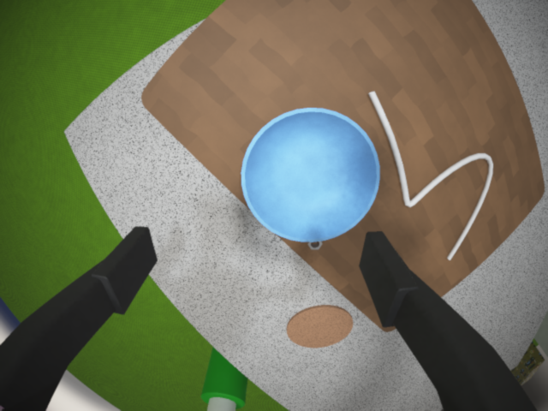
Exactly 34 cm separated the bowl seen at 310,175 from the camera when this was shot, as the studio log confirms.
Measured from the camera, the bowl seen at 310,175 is 34 cm away.
